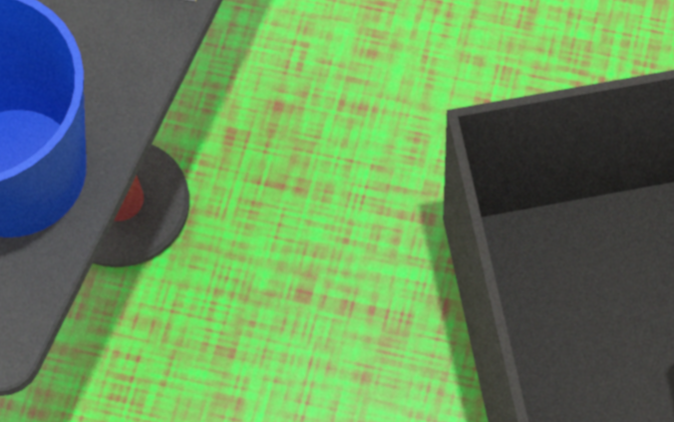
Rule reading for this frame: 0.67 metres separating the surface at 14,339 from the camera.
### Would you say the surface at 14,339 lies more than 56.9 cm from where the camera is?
Yes.

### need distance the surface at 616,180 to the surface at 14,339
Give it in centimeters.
31.8

